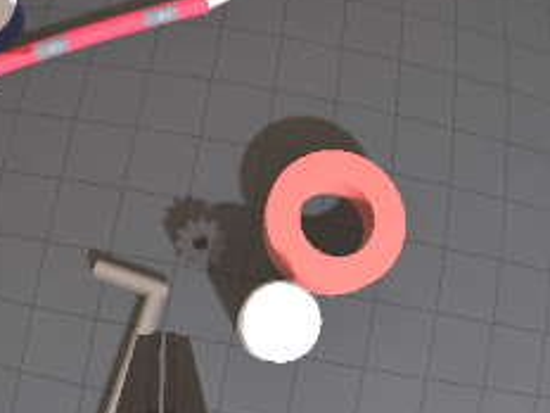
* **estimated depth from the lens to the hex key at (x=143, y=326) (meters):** 0.241
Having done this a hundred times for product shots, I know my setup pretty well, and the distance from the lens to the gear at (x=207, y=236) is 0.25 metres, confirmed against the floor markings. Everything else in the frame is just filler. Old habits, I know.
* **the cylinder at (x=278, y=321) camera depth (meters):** 0.221
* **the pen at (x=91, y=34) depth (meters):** 0.27
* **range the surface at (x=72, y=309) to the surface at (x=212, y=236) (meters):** 0.07
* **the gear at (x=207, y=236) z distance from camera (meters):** 0.25
